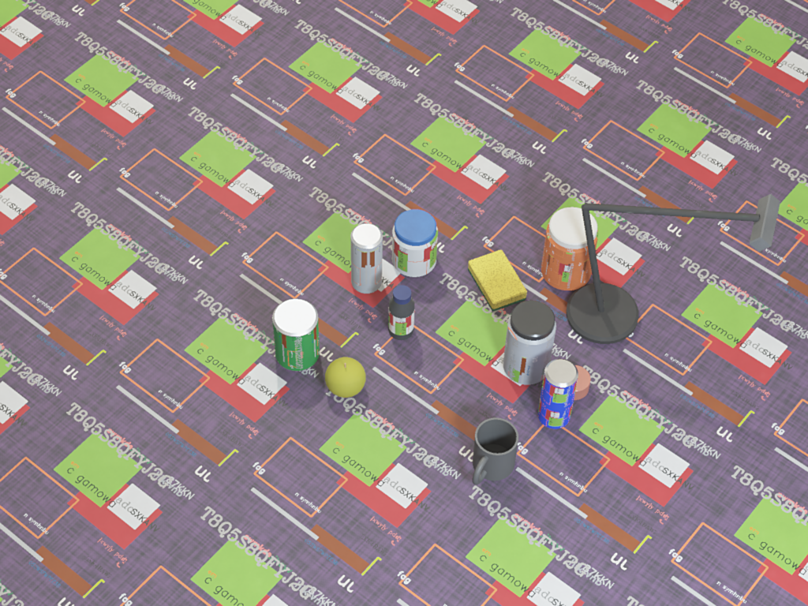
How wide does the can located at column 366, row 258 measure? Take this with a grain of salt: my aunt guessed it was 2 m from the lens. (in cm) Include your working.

Distance ≈ 278.2 cm
Endpoints: (351, 258), (382, 258)
Span in the image = 382 − 351 = 31 px
Focal length ≈ 1660 px
Physical span = distance × span in the image ÷ focal length = 278.2 × 31 ÷ 1660 = 5.2 cm
